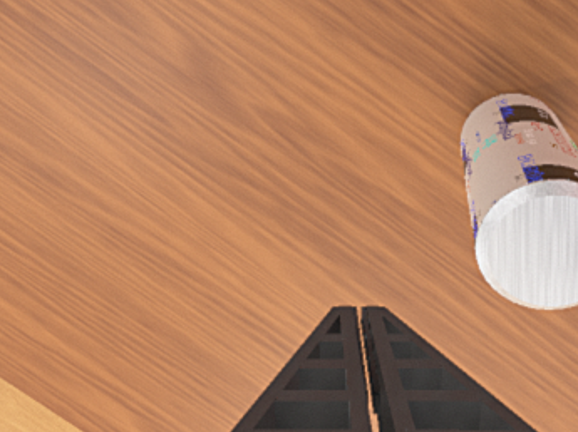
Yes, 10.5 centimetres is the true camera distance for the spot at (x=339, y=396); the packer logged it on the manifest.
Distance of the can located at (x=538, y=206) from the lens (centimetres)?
21.6
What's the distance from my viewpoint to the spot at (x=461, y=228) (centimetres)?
36.9
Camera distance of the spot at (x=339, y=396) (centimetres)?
10.5
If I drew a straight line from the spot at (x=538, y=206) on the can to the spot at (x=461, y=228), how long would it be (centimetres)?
15.5
